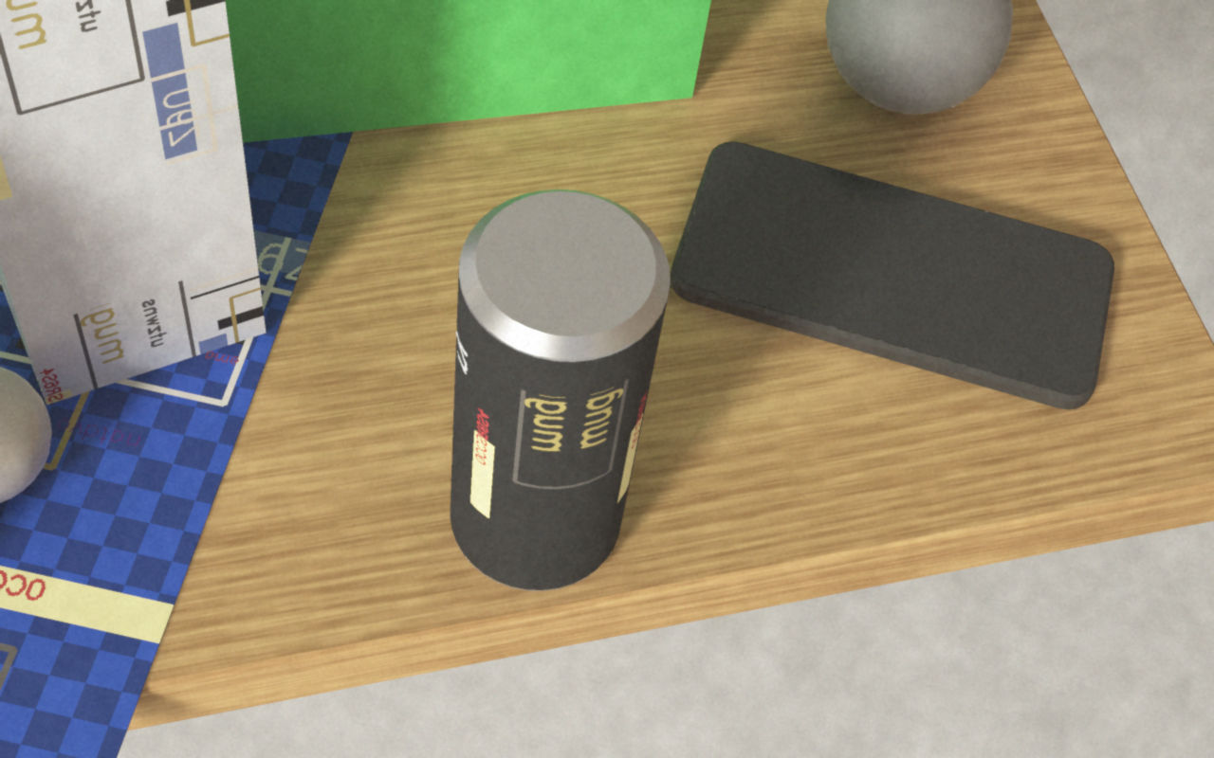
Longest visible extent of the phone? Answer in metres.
approximately 0.147 m
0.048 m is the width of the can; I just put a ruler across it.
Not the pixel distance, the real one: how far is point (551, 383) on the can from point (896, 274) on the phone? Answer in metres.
approximately 0.196 m
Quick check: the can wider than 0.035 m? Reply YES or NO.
YES
